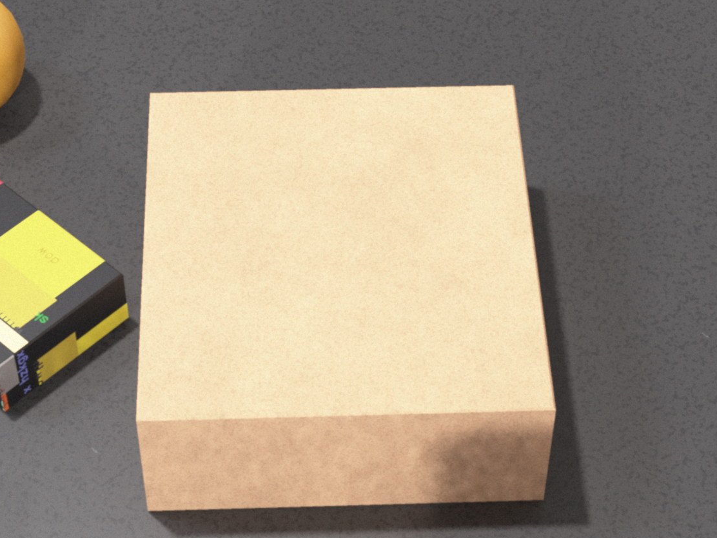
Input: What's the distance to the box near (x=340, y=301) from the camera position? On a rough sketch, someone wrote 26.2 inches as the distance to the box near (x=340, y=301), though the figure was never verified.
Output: approximately 29.9 inches
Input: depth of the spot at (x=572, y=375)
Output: approximately 32 inches
